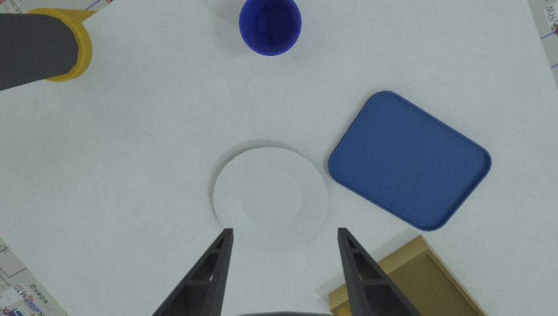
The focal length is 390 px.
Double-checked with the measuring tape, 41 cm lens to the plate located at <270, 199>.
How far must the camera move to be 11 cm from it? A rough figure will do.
30 cm
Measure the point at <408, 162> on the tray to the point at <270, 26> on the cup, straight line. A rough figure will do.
Roughly 19 cm
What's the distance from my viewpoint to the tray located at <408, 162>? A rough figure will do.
Roughly 39 cm
